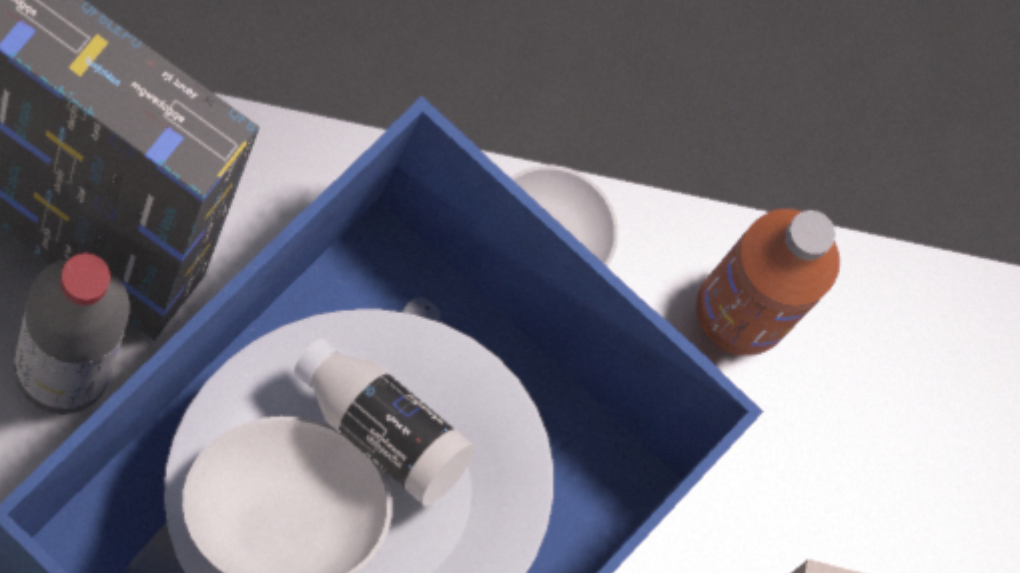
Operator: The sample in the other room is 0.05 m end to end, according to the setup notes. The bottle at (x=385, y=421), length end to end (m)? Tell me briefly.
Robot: About 0.13 m, I think.
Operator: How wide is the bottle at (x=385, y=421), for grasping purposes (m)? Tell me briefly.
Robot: Close to 0.05 m.
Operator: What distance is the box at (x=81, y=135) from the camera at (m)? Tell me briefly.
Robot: Maybe 1.94 m.
